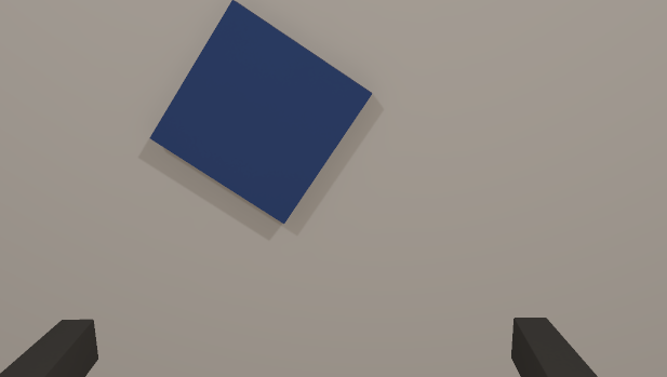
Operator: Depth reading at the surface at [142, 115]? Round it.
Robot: 18 cm
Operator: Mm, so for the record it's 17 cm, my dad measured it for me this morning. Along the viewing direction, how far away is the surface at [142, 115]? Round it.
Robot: 17 cm
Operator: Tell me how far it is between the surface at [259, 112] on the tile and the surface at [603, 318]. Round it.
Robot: 13 cm
